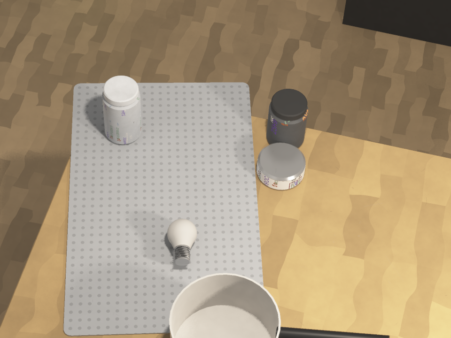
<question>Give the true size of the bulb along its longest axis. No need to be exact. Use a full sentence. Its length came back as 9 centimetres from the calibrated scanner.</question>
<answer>The span of the bulb along its longest direction is 9 centimetres.</answer>
